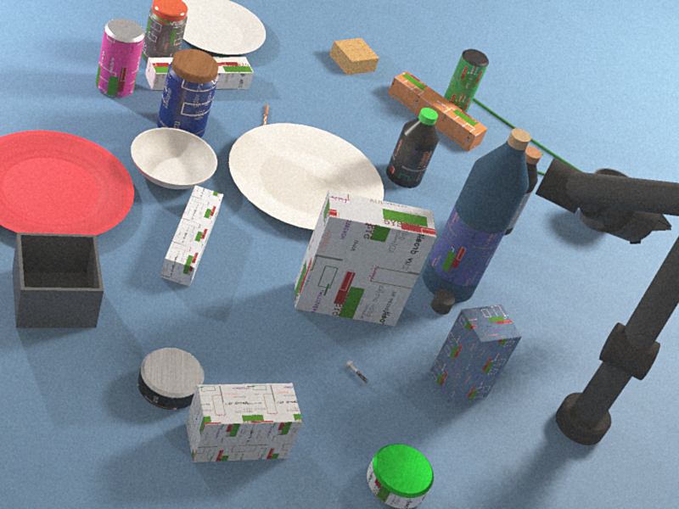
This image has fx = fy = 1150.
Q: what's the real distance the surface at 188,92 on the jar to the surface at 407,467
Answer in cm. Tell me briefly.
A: The distance is about 72 cm.
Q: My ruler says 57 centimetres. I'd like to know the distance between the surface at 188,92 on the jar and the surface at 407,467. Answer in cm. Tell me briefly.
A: I get 57 cm.
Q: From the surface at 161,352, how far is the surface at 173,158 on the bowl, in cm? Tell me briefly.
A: Straight line: 36 cm.
